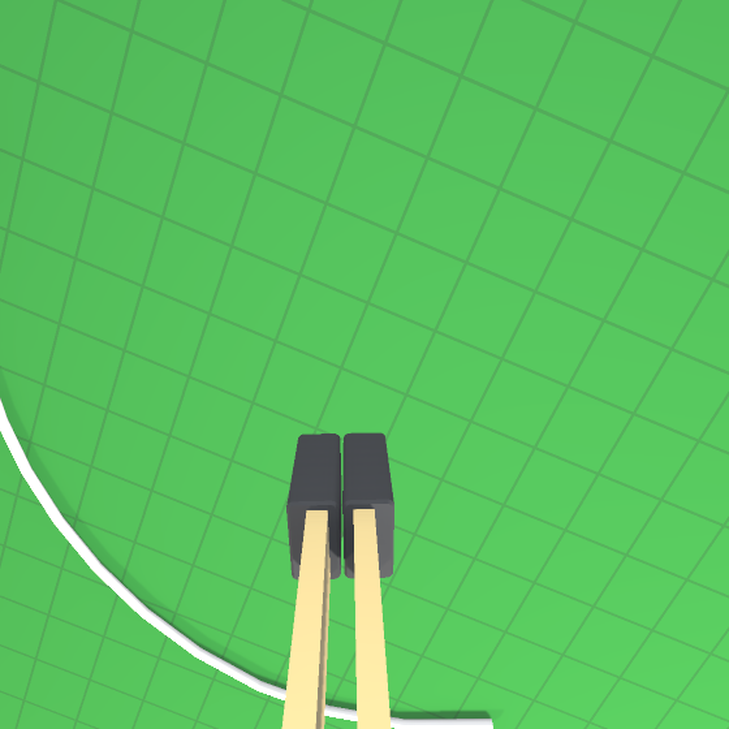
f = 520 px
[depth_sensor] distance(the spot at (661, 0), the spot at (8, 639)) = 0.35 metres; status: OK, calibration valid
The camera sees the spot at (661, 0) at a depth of 0.155 metres.
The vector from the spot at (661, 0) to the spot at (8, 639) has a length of 0.35 metres.
